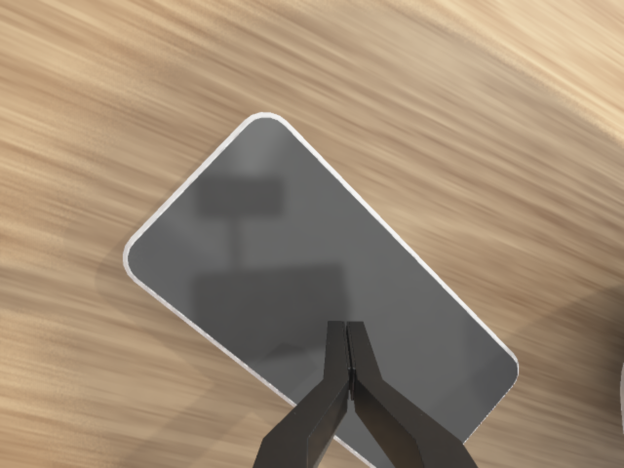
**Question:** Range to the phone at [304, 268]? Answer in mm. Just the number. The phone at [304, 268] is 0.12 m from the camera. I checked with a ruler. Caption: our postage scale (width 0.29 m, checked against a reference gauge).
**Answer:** 120

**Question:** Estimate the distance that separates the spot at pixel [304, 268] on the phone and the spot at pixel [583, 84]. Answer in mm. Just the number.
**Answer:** 141

